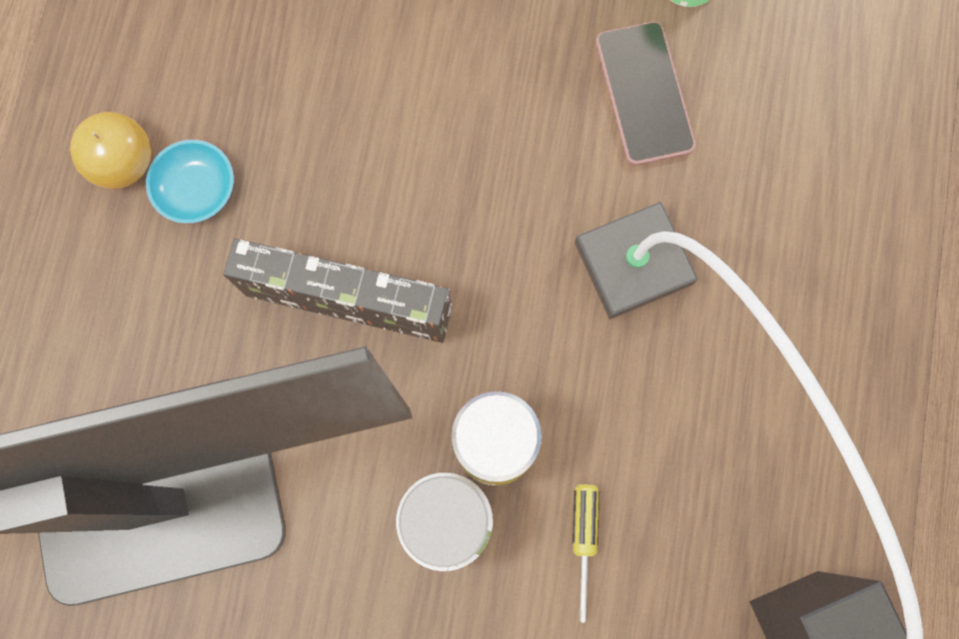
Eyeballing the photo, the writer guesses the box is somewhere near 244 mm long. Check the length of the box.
201 mm

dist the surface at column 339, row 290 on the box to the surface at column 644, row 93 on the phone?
368 mm

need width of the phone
69 mm

